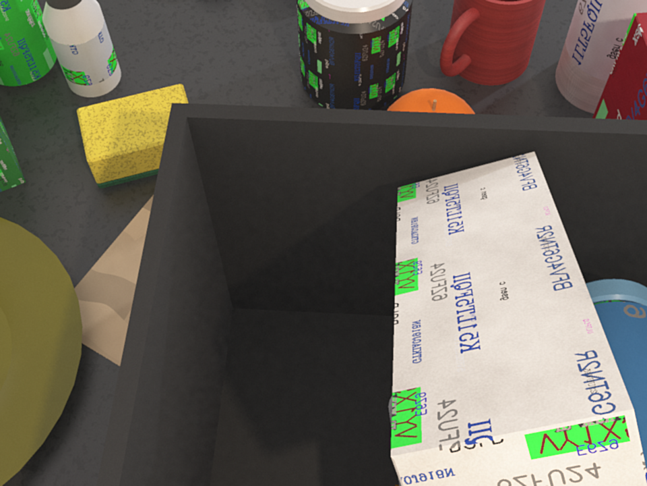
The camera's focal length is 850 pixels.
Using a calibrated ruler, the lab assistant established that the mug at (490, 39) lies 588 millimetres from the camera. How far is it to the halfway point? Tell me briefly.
That would be 294 millimetres.

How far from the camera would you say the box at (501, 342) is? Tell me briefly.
Depth: 249 millimetres.

